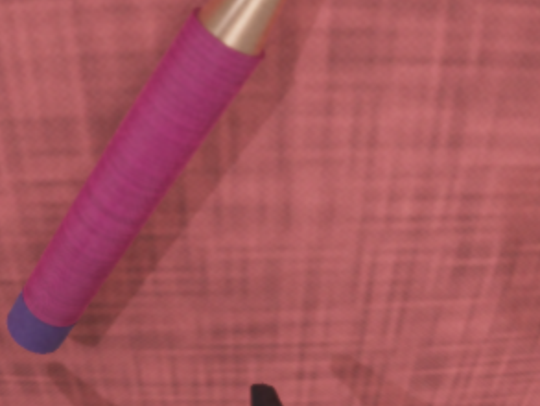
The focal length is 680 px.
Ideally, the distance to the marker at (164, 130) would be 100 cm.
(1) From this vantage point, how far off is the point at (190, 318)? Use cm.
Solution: 17.9 cm
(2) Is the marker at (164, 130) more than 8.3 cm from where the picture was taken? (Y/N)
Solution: Y
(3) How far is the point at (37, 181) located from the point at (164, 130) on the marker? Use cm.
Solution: 4.2 cm
